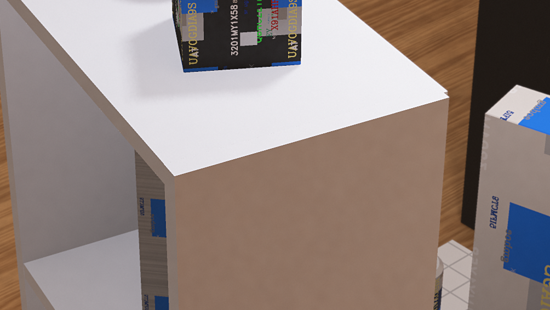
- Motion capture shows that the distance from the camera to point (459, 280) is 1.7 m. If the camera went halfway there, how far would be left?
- That comes to 0.85 m.
